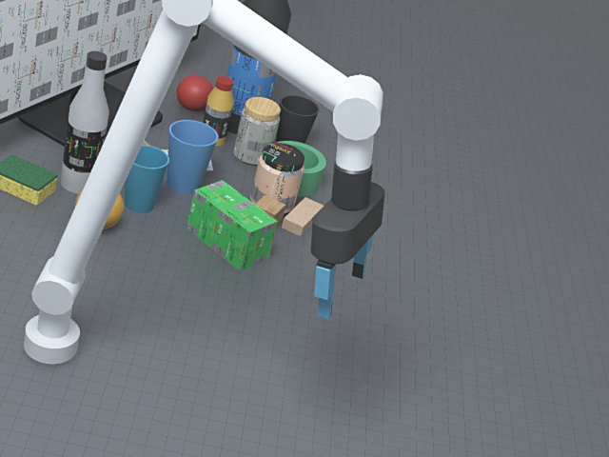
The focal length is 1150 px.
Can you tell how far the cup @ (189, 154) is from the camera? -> approx. 1.84 m
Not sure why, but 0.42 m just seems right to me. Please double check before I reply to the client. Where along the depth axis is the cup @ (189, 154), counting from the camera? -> approx. 1.84 m
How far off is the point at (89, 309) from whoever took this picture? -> approx. 1.6 m
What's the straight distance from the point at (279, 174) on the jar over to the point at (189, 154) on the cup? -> approx. 0.15 m
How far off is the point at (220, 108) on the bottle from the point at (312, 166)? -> approx. 0.19 m
